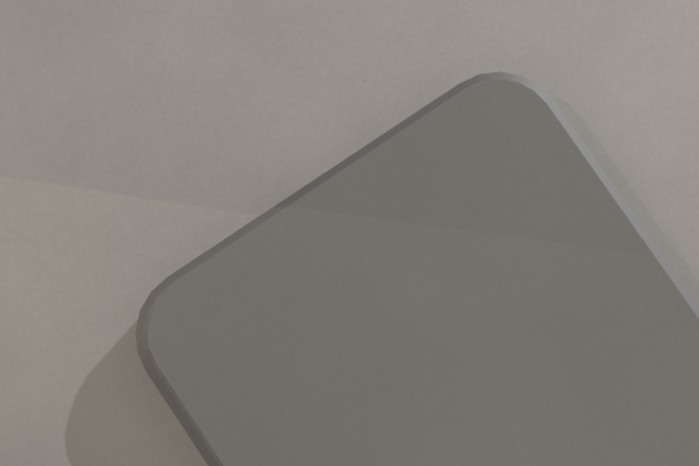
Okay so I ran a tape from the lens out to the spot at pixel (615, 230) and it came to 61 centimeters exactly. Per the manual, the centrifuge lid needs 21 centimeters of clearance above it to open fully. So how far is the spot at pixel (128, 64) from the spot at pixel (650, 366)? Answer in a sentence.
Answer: I get 12.8 centimeters.
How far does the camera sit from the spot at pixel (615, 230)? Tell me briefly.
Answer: 61 centimeters.
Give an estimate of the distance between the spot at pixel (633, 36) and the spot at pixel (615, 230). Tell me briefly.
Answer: Straight line: 4.5 centimeters.
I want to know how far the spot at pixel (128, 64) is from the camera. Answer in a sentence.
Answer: It's 63.4 centimeters away.
